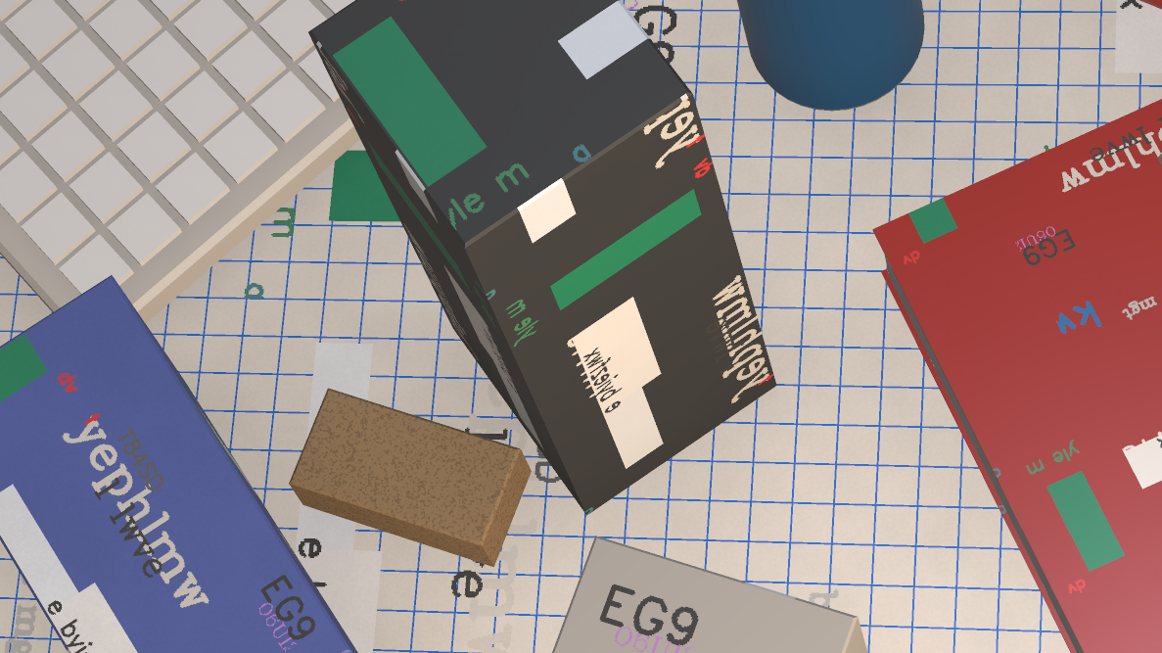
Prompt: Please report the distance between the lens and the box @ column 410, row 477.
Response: 115.4 centimetres

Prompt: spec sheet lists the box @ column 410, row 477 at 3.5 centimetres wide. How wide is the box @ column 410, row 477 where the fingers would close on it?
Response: 3.5 centimetres

